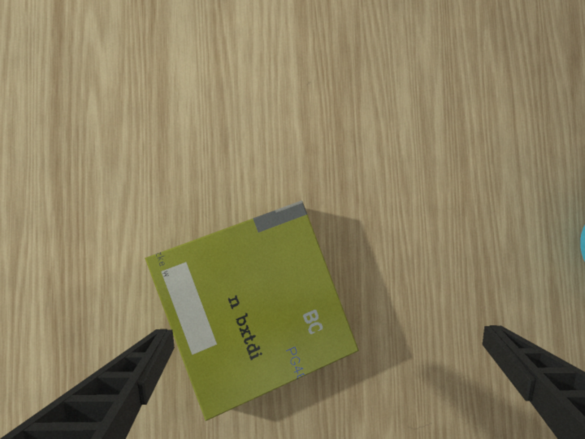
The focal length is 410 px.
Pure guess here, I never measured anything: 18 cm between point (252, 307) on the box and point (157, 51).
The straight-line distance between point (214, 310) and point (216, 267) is 2.1 cm.
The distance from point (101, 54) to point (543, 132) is 27.3 cm.
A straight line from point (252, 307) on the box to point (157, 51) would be 14.9 cm long.
